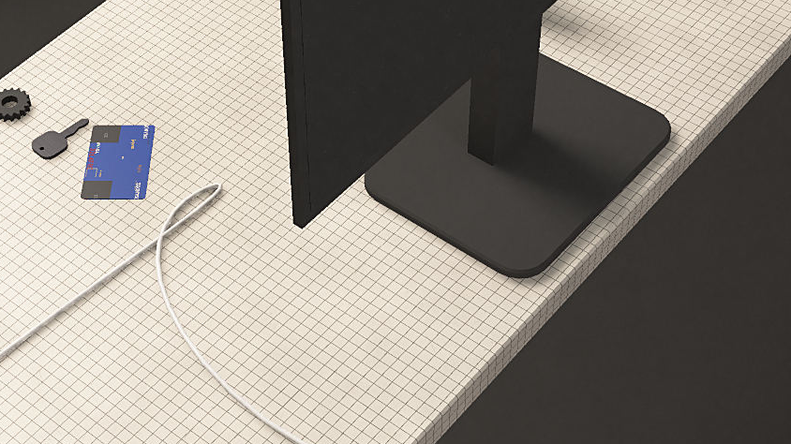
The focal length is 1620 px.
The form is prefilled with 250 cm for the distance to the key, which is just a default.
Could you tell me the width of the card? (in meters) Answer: about 0.05 m
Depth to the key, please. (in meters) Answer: about 1.38 m
